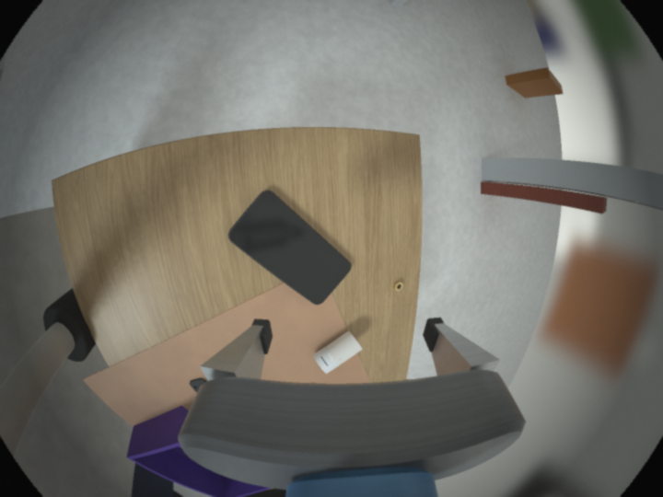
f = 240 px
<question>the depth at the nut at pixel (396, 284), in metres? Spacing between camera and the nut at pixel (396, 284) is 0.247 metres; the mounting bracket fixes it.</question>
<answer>0.247 metres.</answer>
